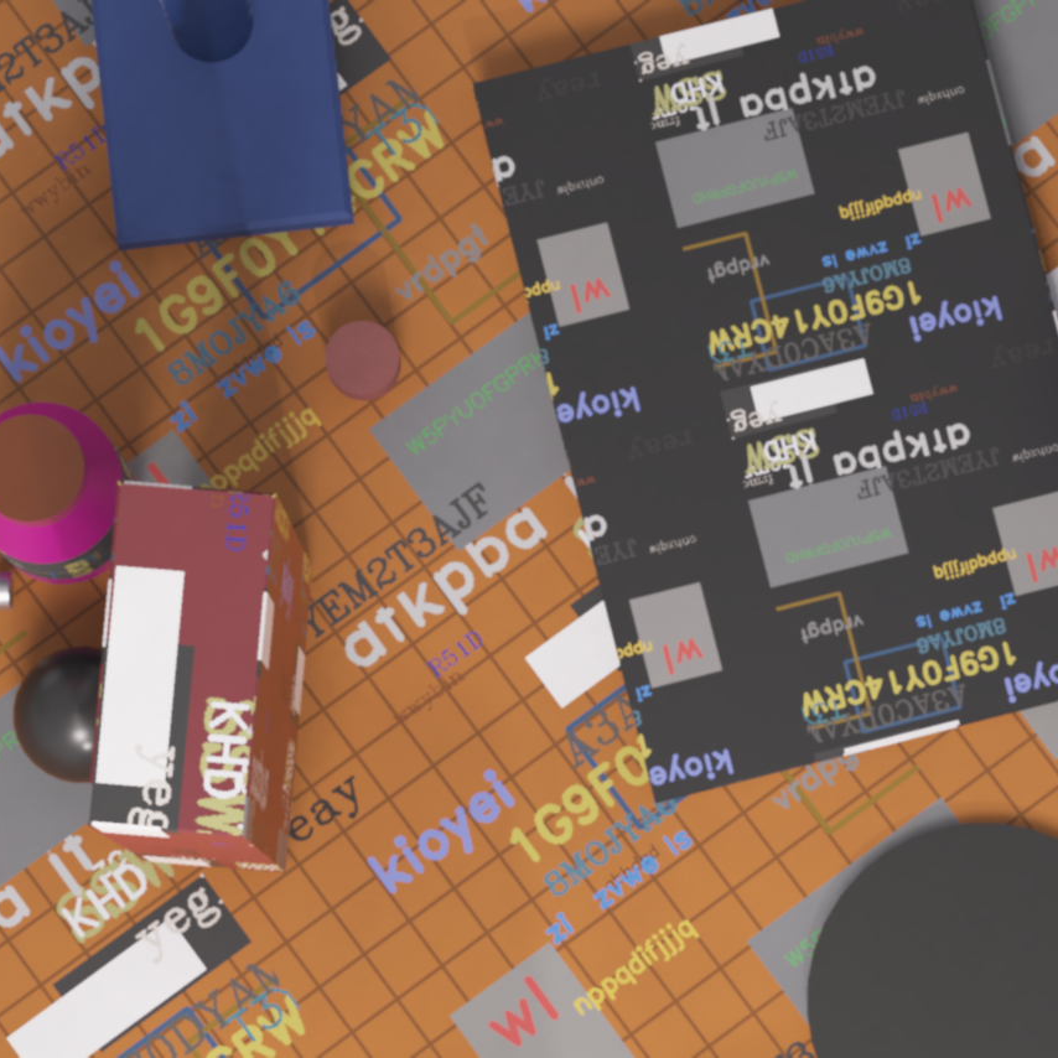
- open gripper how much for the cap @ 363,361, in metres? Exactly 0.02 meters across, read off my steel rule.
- 0.02 meters.
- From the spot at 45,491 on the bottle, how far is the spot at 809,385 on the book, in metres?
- About 0.22 meters.
